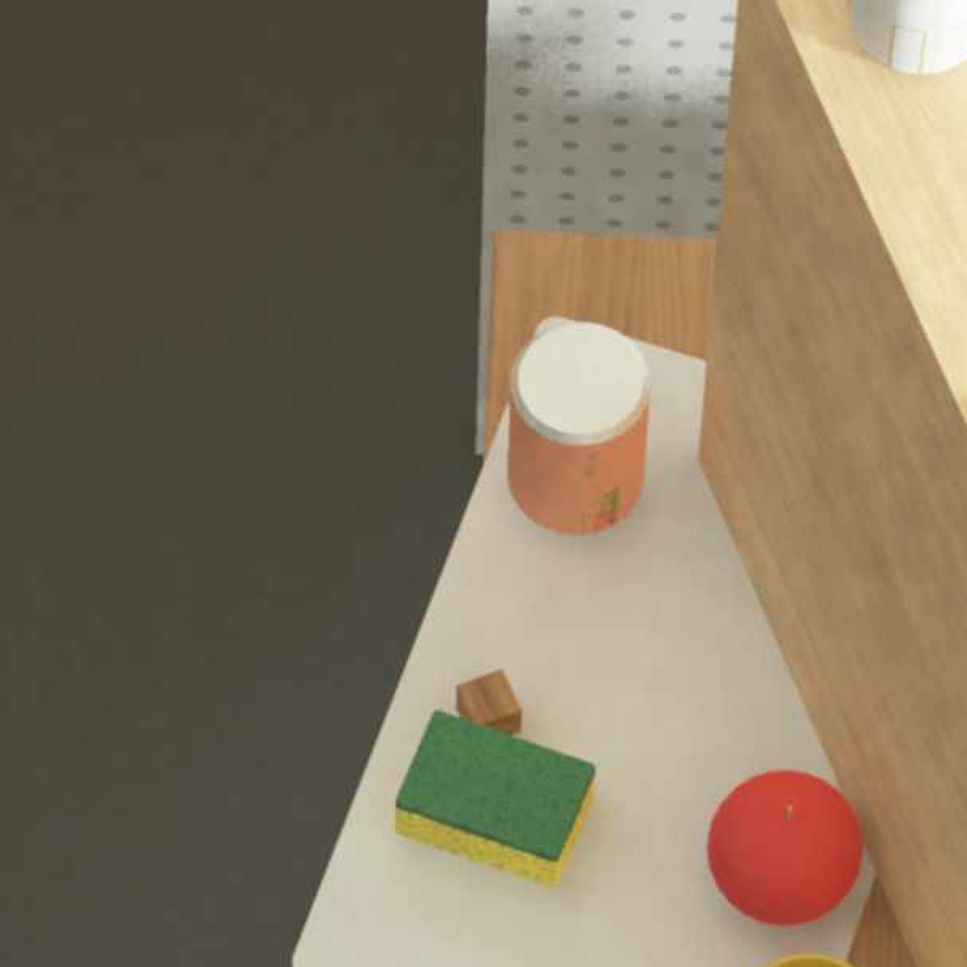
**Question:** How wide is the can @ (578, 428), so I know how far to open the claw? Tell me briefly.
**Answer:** 0.07m wide.

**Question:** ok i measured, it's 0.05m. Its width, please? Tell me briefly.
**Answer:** According to the information above, 0.05m.

